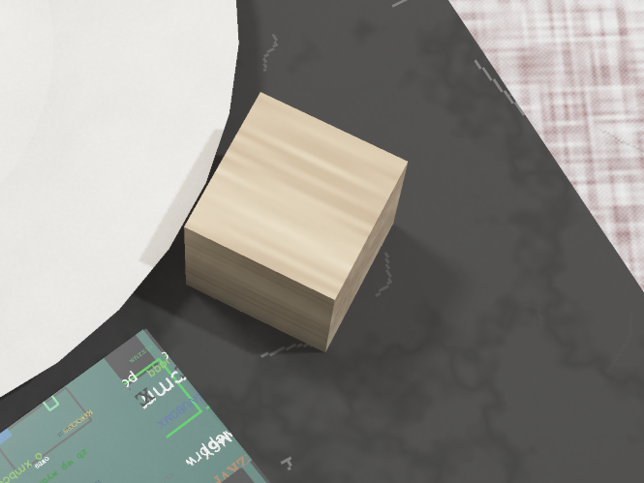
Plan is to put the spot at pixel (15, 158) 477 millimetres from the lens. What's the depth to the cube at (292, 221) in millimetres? 493 millimetres.
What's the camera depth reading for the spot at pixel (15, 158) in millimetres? Maybe 536 millimetres.
